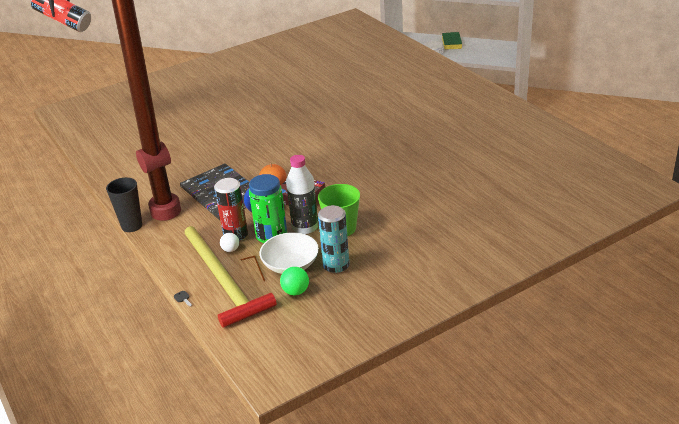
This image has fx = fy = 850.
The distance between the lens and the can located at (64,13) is 1.96 metres.
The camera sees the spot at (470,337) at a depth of 2.65 metres.
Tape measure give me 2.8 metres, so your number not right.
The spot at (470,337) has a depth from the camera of 2.8 metres.
